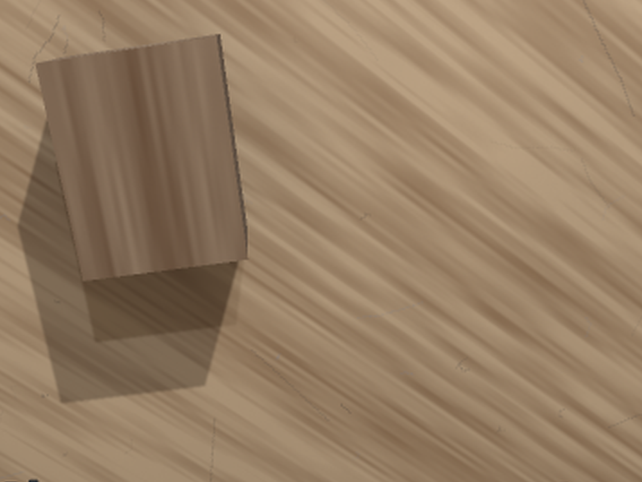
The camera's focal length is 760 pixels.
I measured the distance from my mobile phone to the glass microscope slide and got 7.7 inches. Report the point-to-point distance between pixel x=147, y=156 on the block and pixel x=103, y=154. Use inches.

~0.4 inches

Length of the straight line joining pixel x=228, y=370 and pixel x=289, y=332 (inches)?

~0.9 inches

